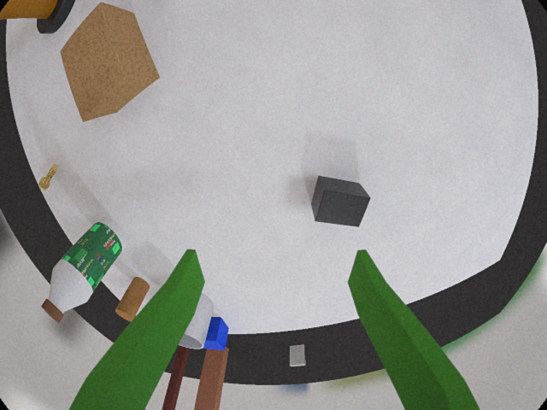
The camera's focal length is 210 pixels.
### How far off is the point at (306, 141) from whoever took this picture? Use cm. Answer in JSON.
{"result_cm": 18.4}

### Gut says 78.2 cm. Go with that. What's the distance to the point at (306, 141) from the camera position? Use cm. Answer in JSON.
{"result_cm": 18.4}

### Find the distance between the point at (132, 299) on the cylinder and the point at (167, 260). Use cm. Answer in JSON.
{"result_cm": 10.7}

